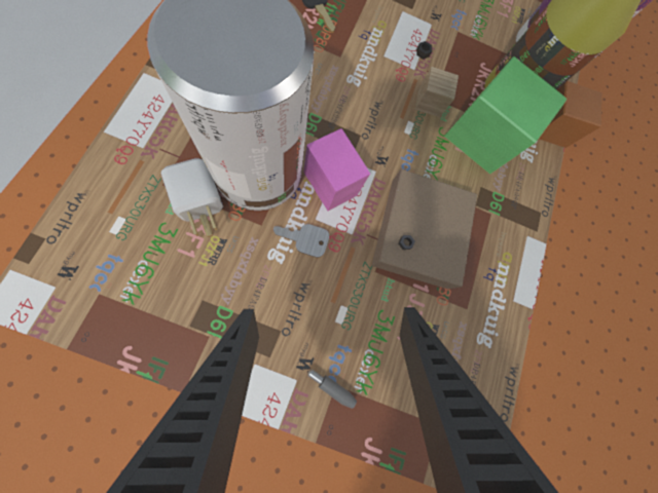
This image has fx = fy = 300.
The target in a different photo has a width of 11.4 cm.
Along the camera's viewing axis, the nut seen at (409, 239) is 21.7 cm out.
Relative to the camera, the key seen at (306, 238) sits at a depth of 22.9 cm.
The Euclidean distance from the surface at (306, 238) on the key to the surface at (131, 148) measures 14.9 cm.
